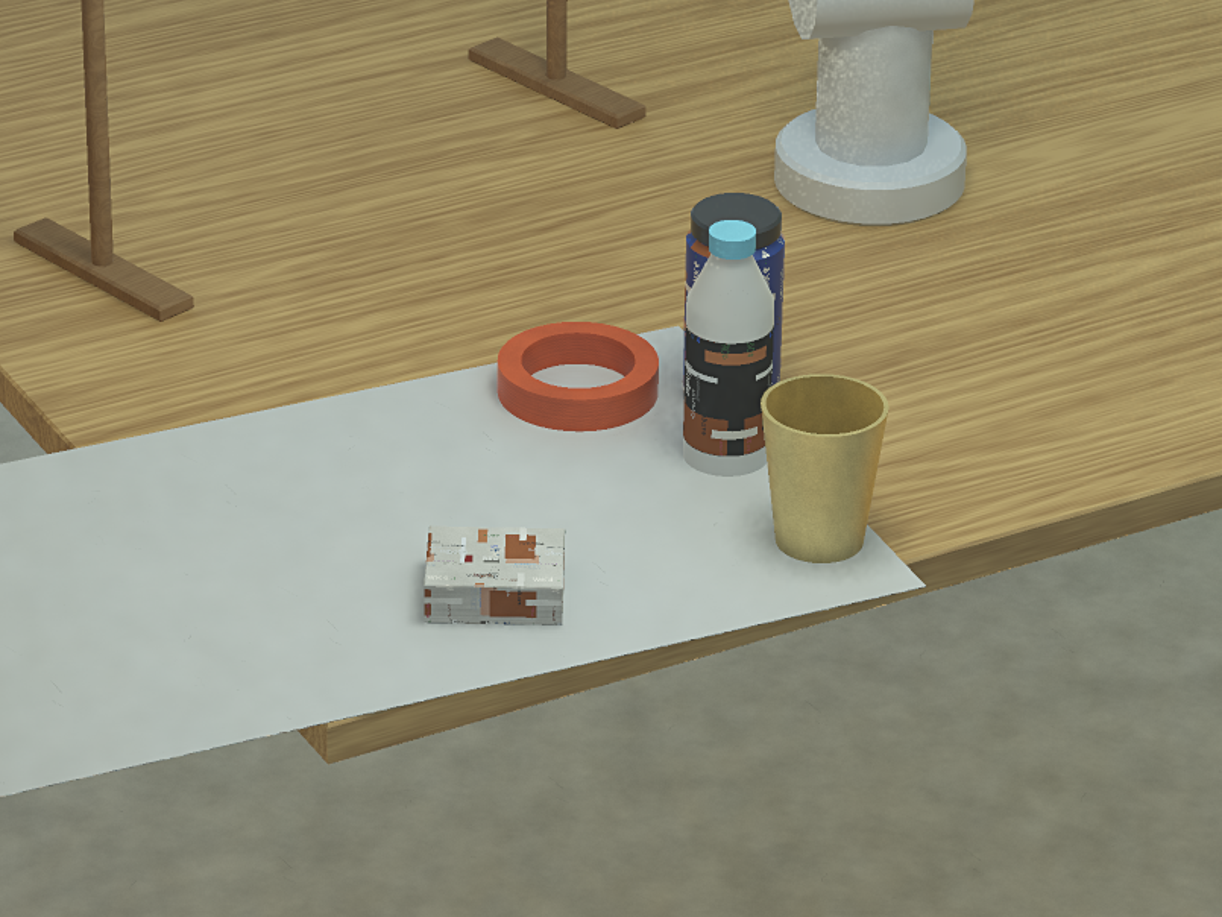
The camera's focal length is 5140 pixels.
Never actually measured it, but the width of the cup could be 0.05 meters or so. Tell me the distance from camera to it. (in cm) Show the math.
Actual size ~ 6.7 cm
Endpoints: (768, 468), (876, 468)
Size in pixels = 876 - 768 = 108 px
Depth = focal length * actual size / size in pixels = 5140 * 6.7 / 108 = 318.9 cm
